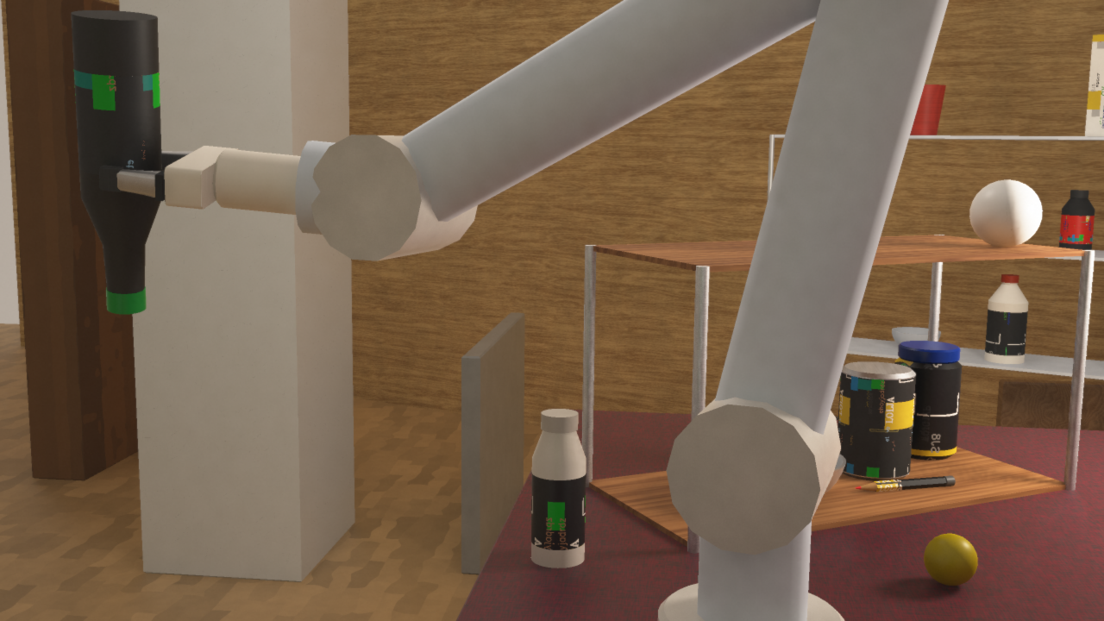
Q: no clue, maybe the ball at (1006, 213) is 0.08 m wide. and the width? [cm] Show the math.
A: Distance from the camera ≈ 110.5 cm
Edge pixels: (981, 238), (1030, 189)
Size in pixels = √((1030 - 981)² + (238 - 189)²) = 69 px
Focal length ≈ 1130 px
Real size = distance from the camera · size in pixels / focal length = 110.5 · 69 / 1130 = 6.7 cm
